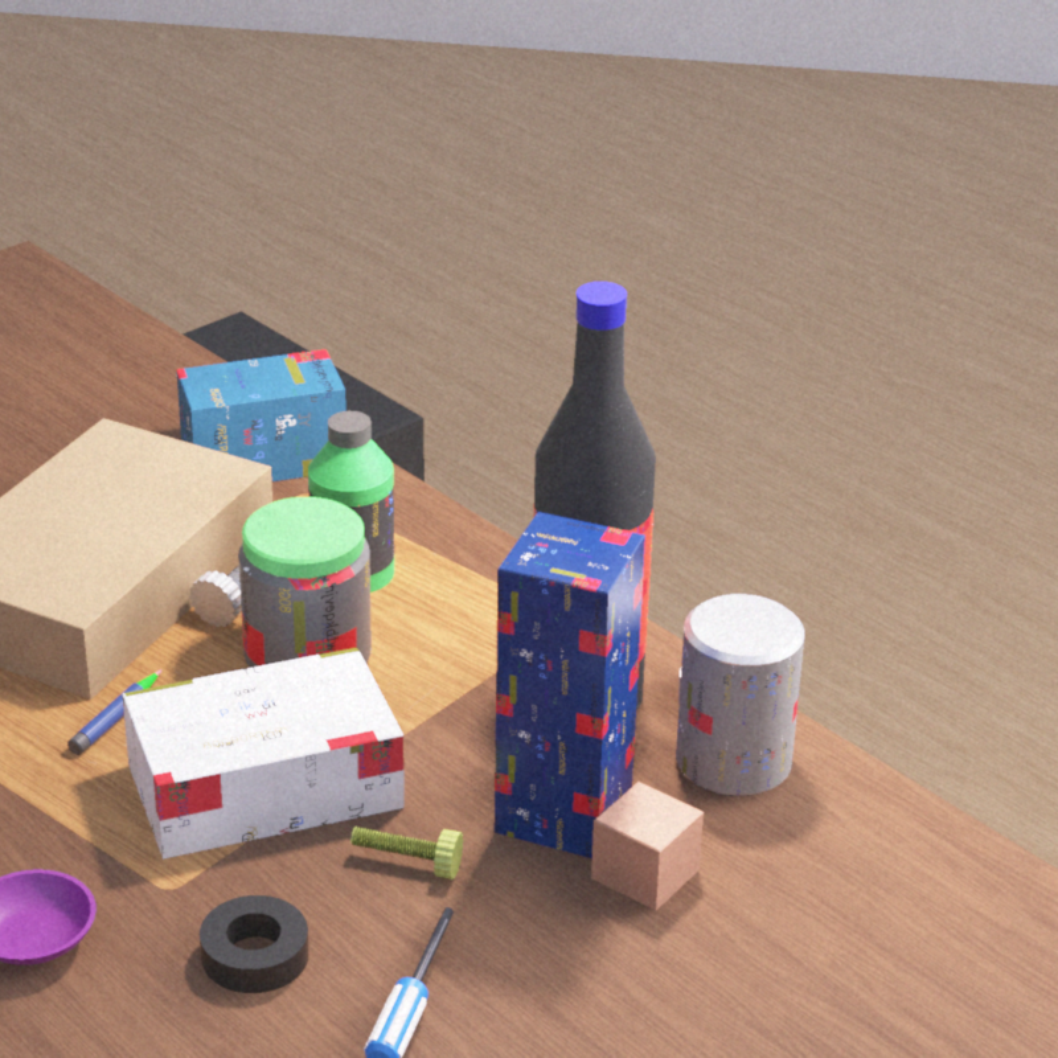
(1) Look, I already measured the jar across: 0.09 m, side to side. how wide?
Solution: 0.09 m
